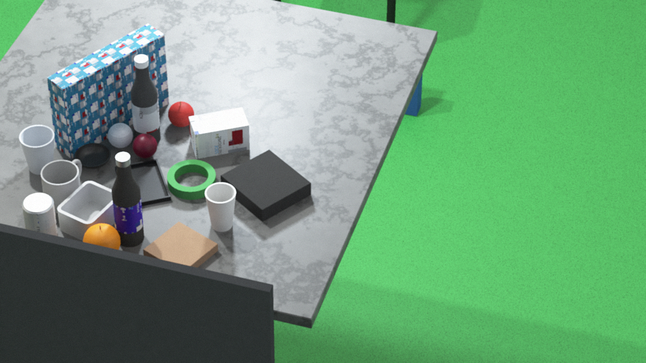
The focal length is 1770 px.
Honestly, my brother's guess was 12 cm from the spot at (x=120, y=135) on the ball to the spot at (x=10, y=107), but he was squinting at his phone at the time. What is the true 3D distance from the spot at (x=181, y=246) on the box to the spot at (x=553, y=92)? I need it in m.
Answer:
2.2
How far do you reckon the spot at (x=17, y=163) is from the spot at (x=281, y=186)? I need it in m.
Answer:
0.61
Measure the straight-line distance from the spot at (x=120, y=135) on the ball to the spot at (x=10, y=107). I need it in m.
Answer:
0.32
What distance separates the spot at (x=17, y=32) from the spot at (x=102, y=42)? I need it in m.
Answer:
1.63
